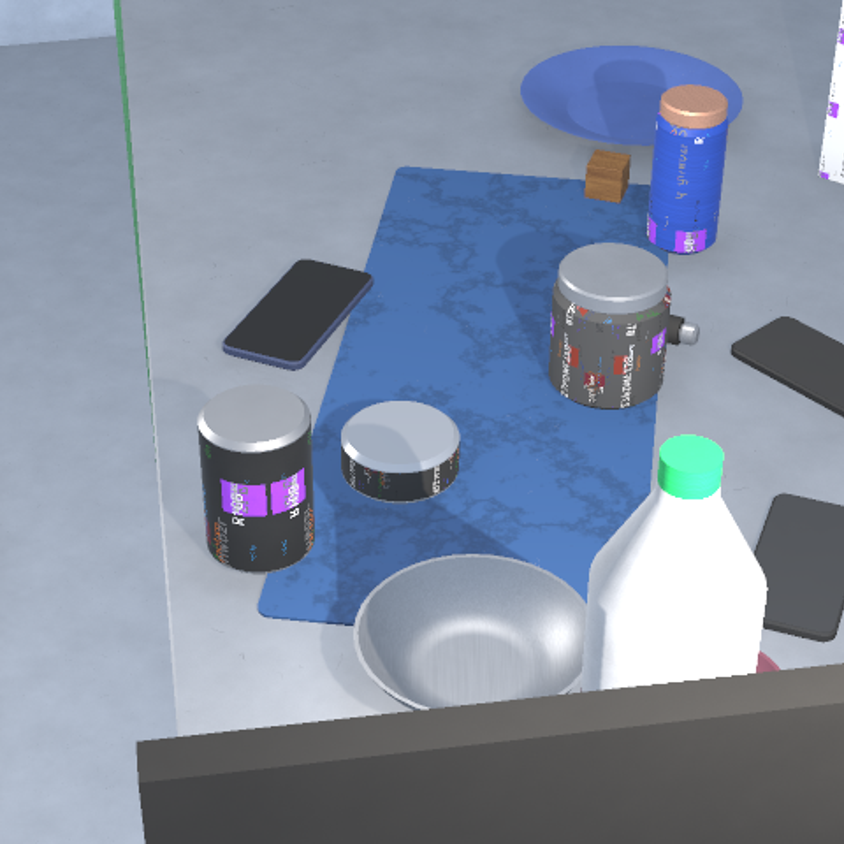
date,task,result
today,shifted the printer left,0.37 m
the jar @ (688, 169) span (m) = 0.14
